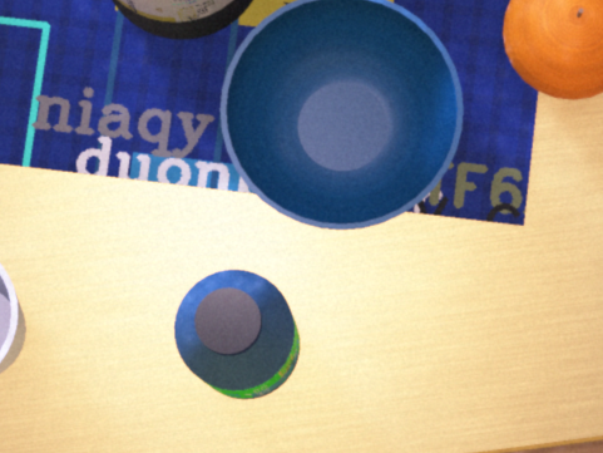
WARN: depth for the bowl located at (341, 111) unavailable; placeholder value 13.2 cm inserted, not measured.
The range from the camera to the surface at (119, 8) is 104.6 cm.
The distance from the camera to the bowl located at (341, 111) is 104.5 cm.
